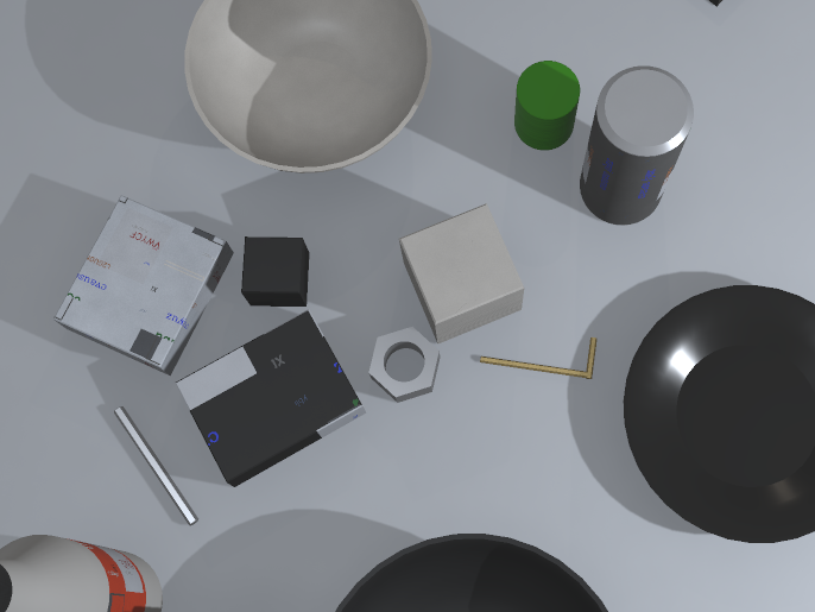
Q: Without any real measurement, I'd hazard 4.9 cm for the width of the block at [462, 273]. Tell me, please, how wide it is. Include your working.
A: Depth: about 76.6 cm
Edge pixels: (415, 292), (509, 253)
Size in pixels = sqrt((509 - 415)^2 + (292 - 253)^2) = 102 px
Focal length: about 1310 px
Real size = depth * size in pixels / focal length = 76.6 * 102 / 1310 = 6.0 cm
